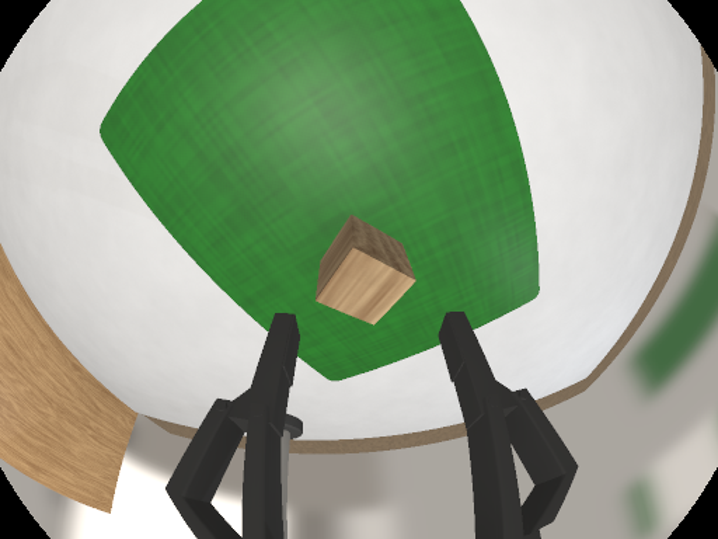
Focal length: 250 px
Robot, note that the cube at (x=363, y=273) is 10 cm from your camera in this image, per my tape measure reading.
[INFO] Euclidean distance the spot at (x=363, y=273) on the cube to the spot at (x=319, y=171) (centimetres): 4.8
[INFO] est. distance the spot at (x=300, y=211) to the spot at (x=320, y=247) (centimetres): 2.2
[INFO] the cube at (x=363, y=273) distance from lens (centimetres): 10
